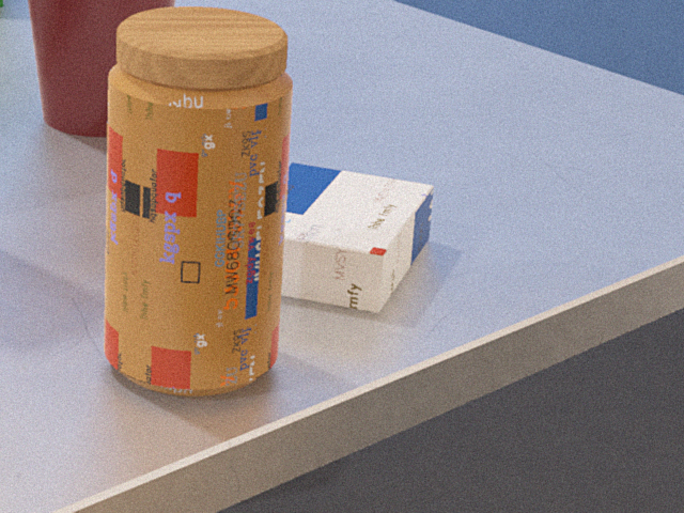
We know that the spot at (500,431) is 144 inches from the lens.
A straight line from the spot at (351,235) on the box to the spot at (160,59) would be 9 inches long.
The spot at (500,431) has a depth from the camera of 144 inches.
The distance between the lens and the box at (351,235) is 45 inches.
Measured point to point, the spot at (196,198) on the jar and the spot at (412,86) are 24 inches apart.
